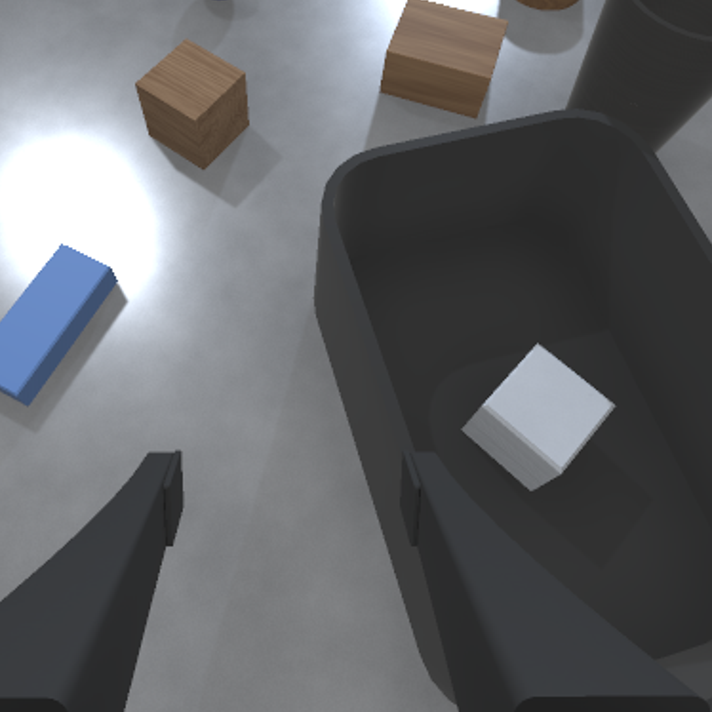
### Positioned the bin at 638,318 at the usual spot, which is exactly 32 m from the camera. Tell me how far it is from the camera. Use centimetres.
Roughly 32.4 cm. The 32 m figure must have the wrong number or unit.

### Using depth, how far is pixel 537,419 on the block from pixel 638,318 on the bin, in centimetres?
8 cm.

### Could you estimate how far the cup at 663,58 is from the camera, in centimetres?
29.9 cm.

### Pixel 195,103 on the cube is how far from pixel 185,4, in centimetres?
13 cm.

